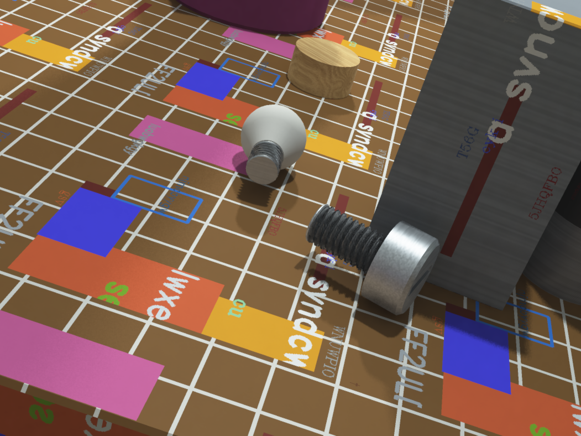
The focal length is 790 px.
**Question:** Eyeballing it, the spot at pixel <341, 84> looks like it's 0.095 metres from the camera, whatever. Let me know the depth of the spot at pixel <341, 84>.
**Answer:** 0.527 metres.

